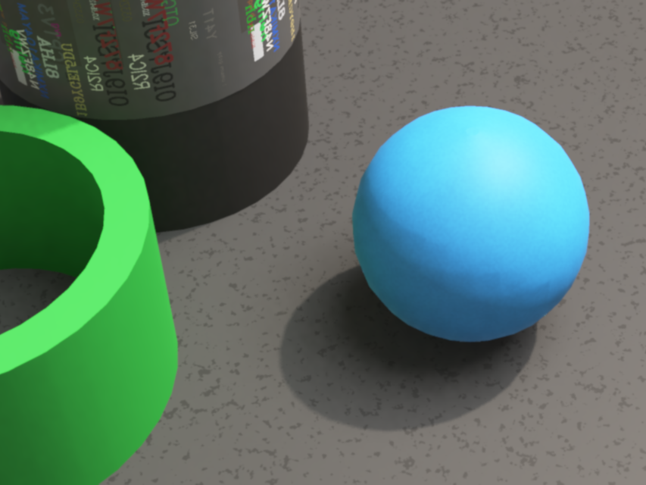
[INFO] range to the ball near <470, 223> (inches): 11
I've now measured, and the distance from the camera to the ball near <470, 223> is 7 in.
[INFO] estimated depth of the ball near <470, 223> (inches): 7
